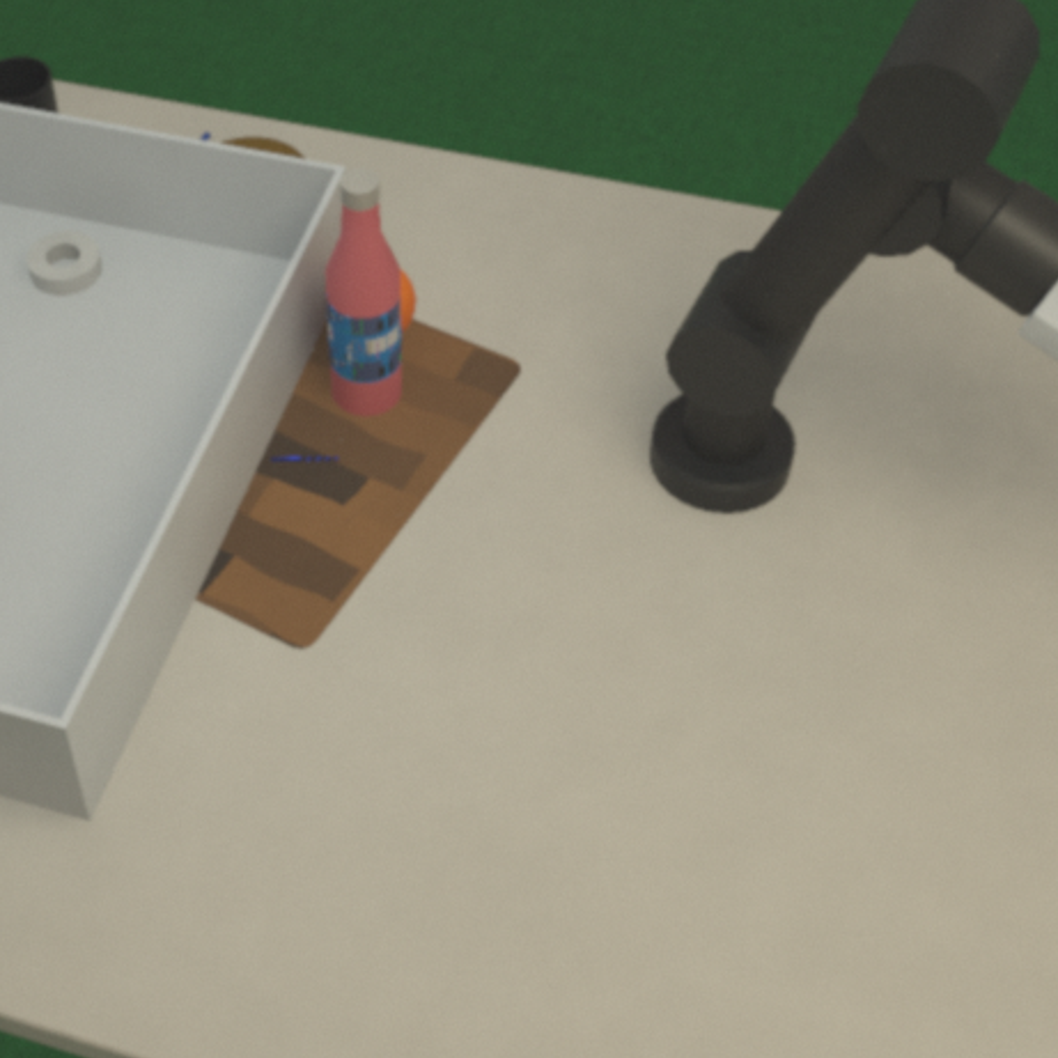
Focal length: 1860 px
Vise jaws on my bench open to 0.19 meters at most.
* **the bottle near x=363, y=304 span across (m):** 0.06
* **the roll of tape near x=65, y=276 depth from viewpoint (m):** 1.67
